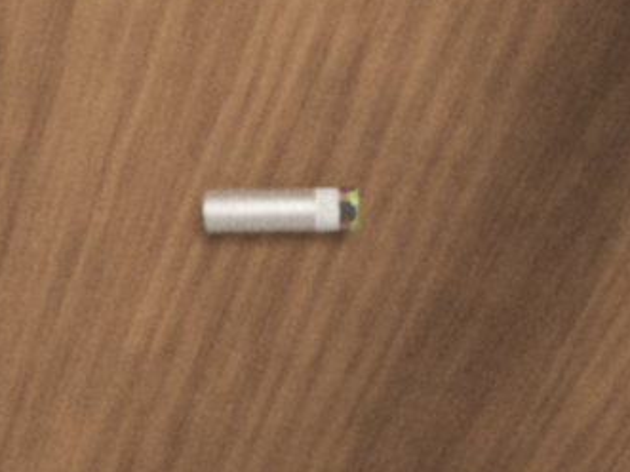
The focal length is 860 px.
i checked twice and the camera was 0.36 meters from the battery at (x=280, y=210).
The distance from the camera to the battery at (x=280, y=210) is 0.36 meters.
